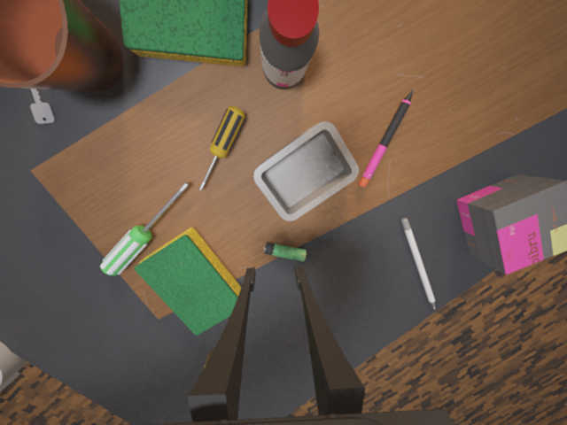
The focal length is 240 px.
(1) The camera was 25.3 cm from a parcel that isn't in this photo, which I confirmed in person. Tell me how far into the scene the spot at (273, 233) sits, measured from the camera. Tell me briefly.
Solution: 29.5 cm from the camera.
